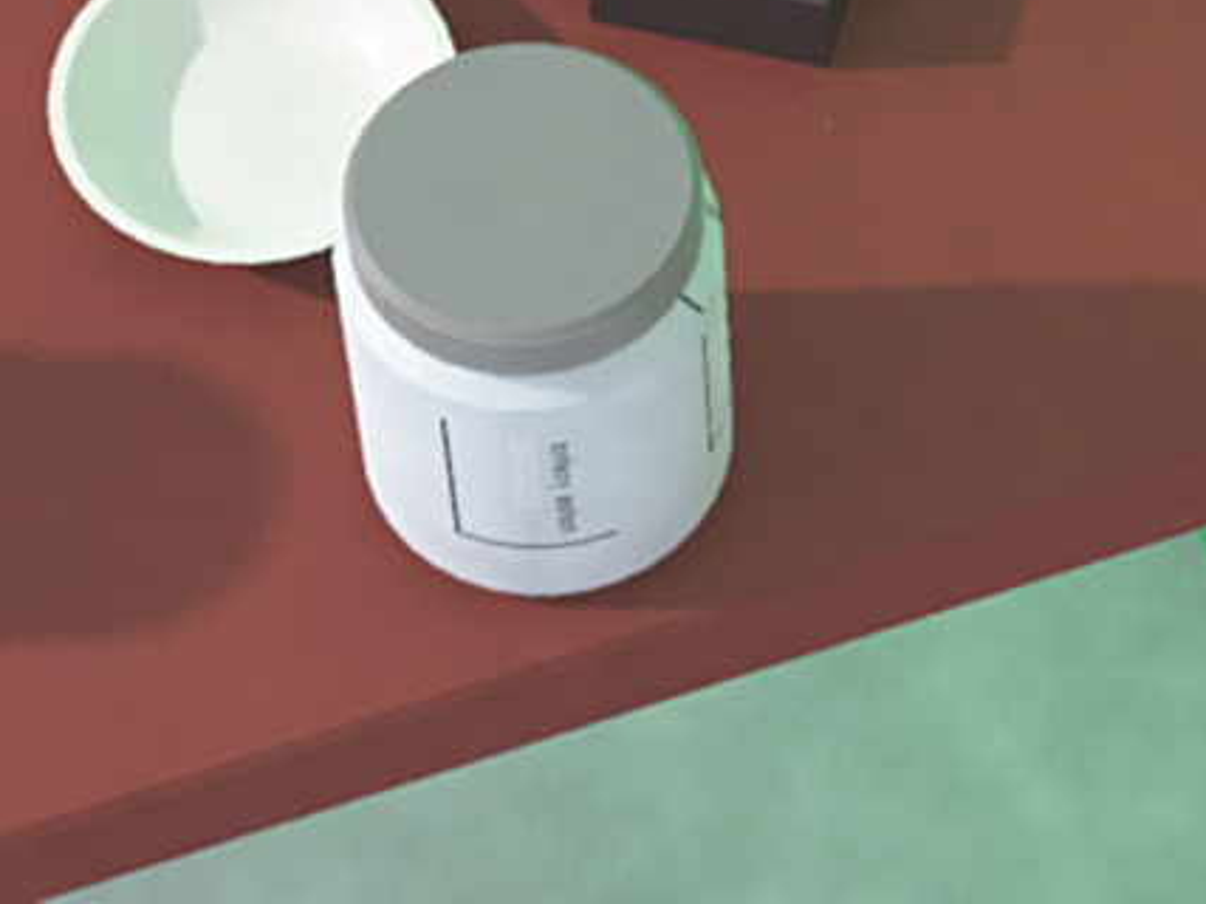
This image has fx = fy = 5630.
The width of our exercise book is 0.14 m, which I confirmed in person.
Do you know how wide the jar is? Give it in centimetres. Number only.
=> 7.1
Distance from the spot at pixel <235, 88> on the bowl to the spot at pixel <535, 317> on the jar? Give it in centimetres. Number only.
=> 16.1
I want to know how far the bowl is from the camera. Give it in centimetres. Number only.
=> 116
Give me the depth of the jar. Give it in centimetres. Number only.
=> 102.2
